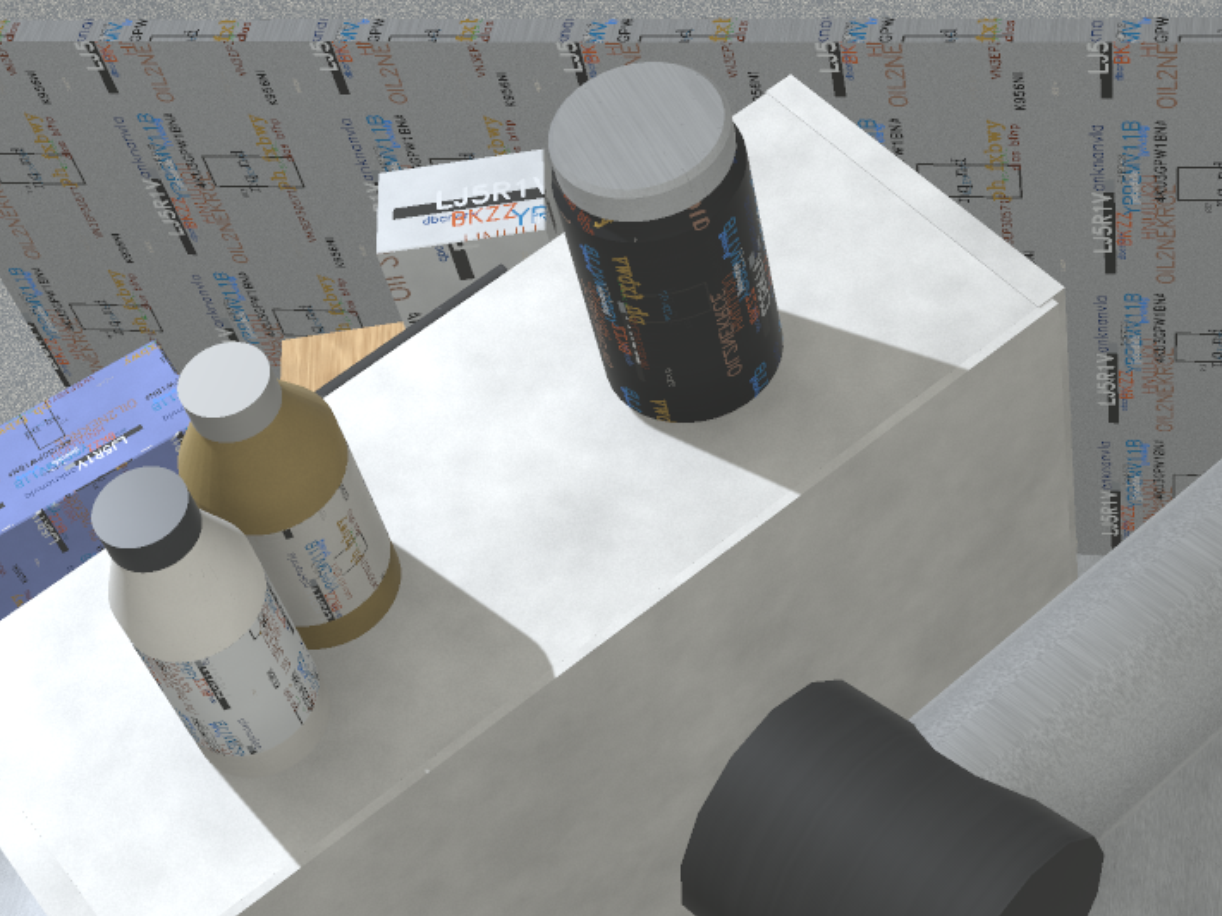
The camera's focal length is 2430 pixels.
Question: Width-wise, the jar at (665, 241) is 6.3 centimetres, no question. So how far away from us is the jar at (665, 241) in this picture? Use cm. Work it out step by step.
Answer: Physical span ≈ 6.3 cm, as given
Edges: (573, 261), (760, 223)
Span in pixels = sqrt((760 - 573)^2 + (261 - 223)^2) = 191 px
Distance from the camera = focal length * physical span / span in pixels = 2430 * 6.3 / 191 = 80.2 cm
